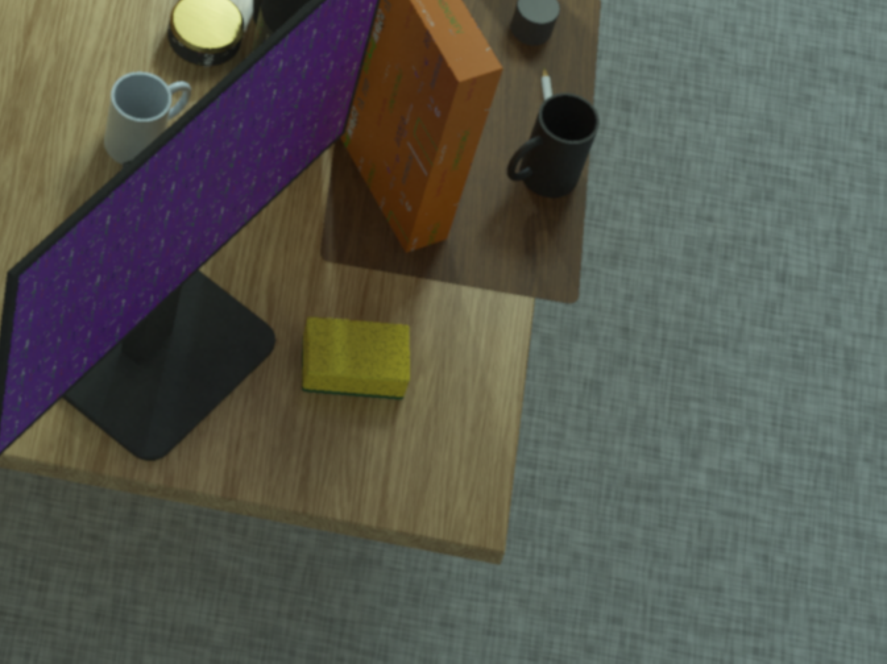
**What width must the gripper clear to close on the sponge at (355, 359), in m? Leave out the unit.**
0.08

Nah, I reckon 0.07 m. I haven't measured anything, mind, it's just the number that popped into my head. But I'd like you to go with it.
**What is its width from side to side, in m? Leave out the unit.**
0.08

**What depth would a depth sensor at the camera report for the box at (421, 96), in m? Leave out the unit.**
3.35

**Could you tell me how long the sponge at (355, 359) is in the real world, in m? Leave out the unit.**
0.11

